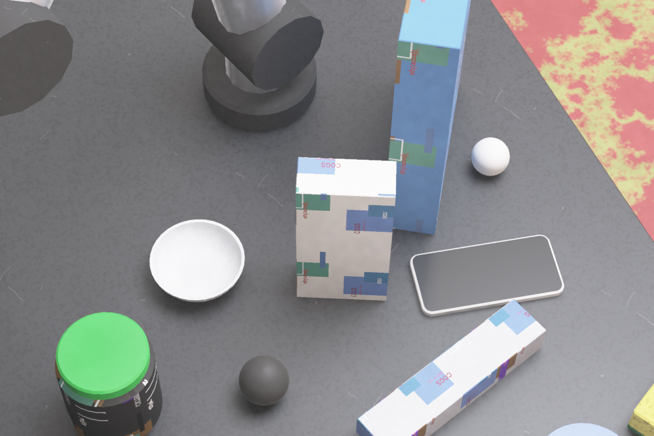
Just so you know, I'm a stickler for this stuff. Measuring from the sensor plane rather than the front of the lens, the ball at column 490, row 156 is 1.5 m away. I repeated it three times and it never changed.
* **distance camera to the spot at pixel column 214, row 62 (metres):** 1.57
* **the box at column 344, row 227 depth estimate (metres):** 1.34
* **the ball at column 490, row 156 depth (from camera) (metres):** 1.5
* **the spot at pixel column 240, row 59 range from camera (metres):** 1.47
